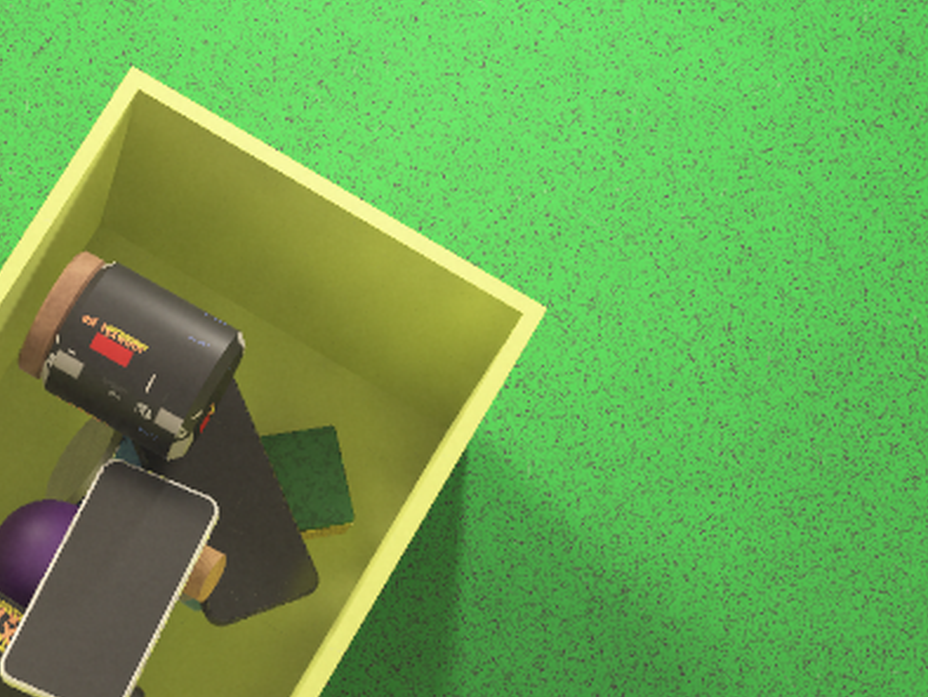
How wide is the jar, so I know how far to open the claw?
It measures about 0.08 meters.
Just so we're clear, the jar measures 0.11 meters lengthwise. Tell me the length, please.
0.11 meters.
